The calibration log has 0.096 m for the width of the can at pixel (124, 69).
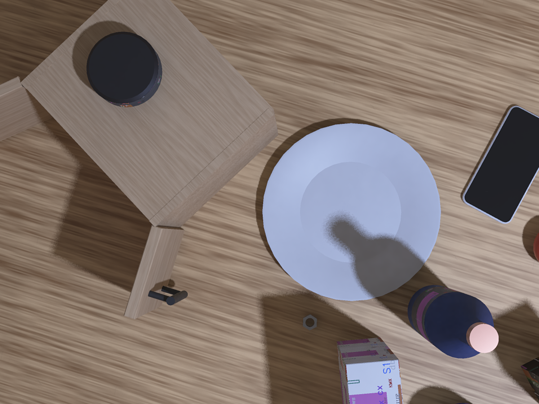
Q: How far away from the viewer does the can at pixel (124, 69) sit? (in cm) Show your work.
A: Real span ≈ 9.6 cm (from the question)
Edge pixels: (97, 42), (151, 96)
Span in pixels = √((151 - 97)² + (96 - 42)²) = 76 px
Focal length ≈ 800 px
Distance from the camera = focal length · real span / span in pixels = 800 · 9.6 / 76 = 101.1 cm
